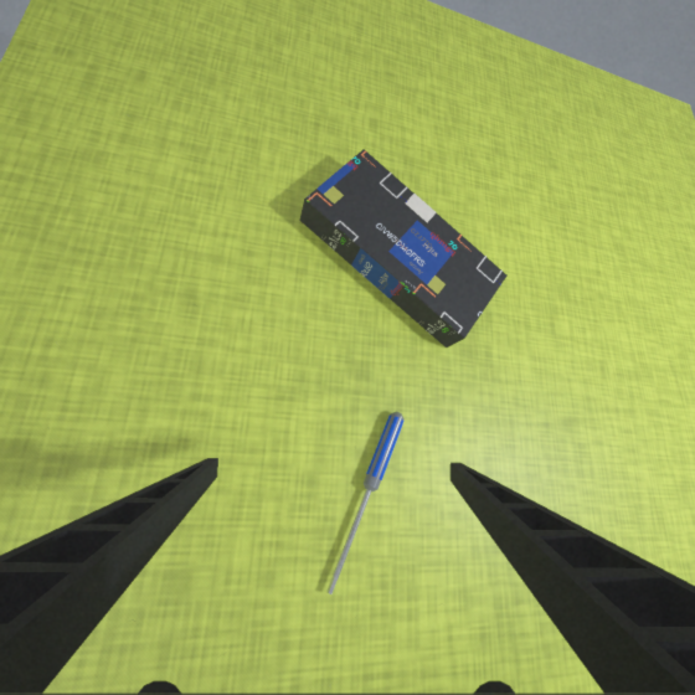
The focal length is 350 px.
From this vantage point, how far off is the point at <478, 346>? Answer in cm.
Approximately 33.1 centimeters.
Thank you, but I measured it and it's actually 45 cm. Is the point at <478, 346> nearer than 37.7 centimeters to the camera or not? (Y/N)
N.
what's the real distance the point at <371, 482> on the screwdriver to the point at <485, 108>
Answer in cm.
Approximately 62.1 centimeters.
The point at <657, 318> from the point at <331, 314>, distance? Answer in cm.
Approximately 53 centimeters.
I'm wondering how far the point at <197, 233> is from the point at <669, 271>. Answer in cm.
Approximately 74.5 centimeters.
